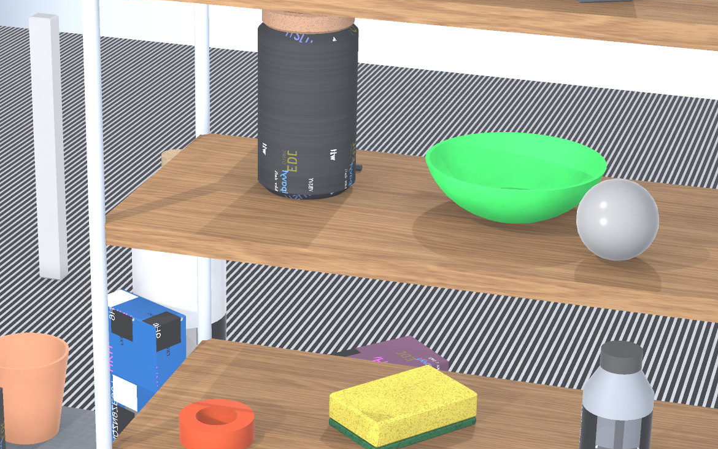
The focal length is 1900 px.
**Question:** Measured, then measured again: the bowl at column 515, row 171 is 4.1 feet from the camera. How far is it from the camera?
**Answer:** In camera coordinates, the bowl at column 515, row 171 has a depth of 4.1 feet.

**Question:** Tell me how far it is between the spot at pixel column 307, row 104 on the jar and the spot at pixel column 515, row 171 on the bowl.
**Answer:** The distance from the spot at pixel column 307, row 104 on the jar to the spot at pixel column 515, row 171 on the bowl is 0.5 feet.

